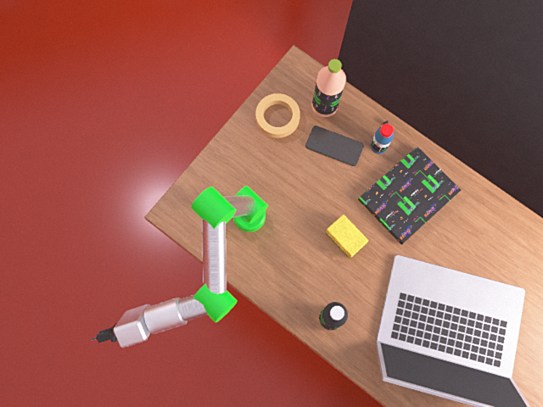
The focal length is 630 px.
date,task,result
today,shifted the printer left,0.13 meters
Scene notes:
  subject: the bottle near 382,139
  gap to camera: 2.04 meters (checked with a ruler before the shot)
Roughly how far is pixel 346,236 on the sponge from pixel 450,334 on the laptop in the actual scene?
~0.45 meters
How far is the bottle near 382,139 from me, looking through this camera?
2.04 meters
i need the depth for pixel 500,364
~1.95 meters
